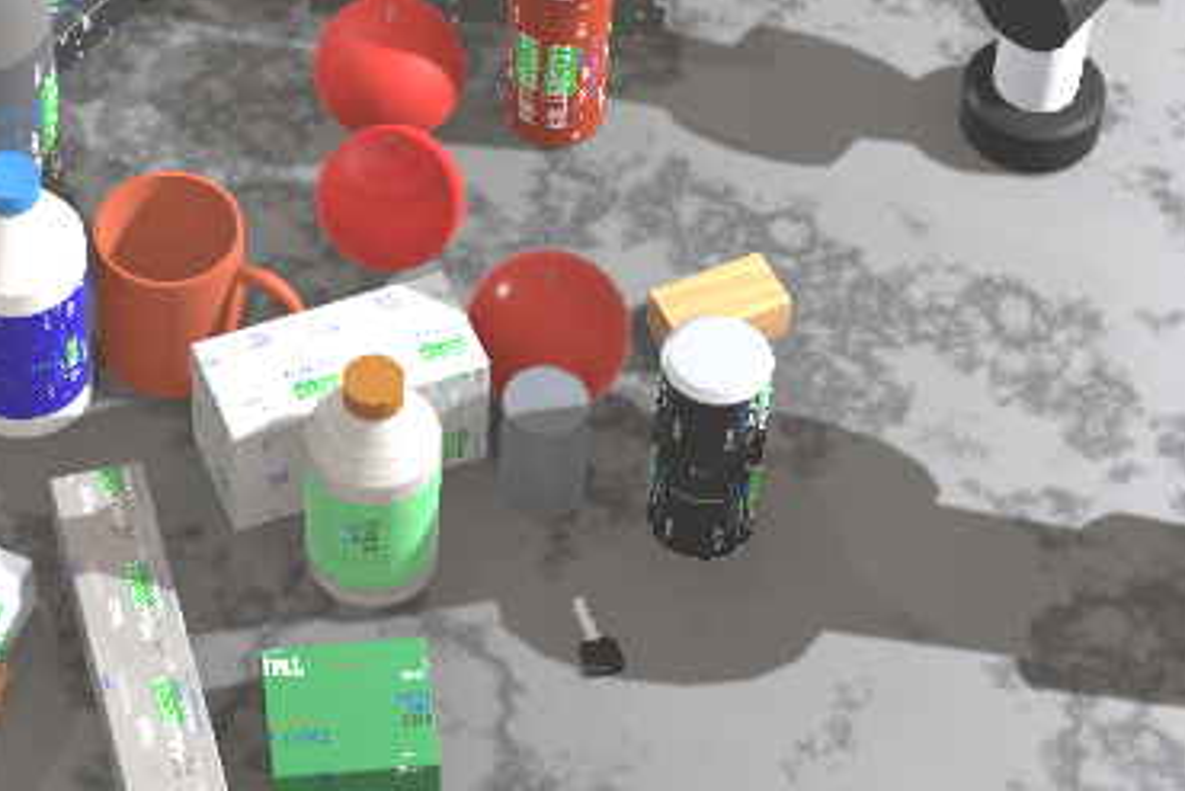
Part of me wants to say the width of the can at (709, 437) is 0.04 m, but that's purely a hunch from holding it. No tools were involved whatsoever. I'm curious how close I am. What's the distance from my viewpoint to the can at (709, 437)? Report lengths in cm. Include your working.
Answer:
Physical span ≈ 5.1 cm
Edge pixels: (654, 432), (762, 442)
Apparent span = √((762 − 654)² + (442 − 432)²) = 108 px
Focal length ≈ 4230 px
Depth = focal length × physical span / apparent span = 4230 × 5.1 / 108 = 199.8 cm
